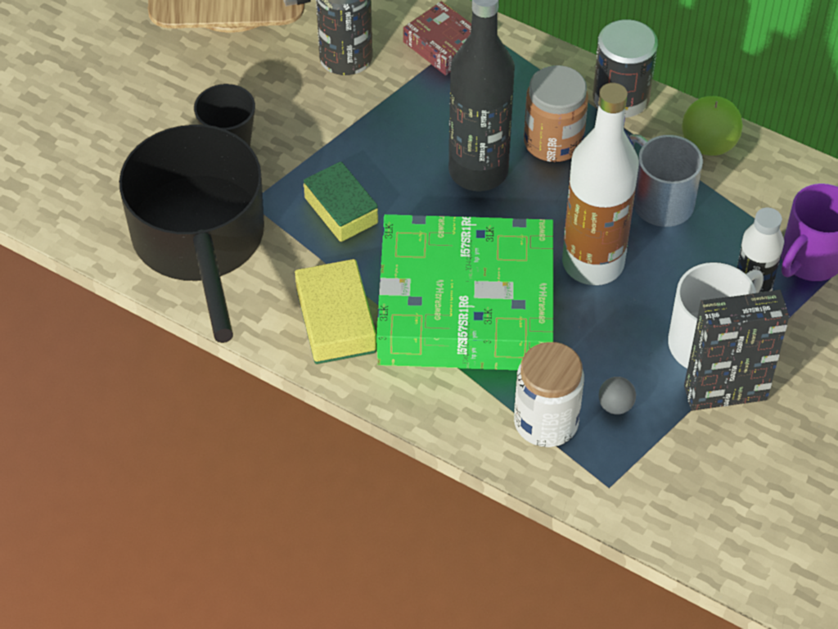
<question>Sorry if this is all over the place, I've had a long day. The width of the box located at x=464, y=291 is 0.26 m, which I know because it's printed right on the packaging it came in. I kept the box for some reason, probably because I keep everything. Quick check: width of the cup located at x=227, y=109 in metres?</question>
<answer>0.1 m</answer>
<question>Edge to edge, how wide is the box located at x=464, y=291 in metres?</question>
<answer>0.26 m wide.</answer>
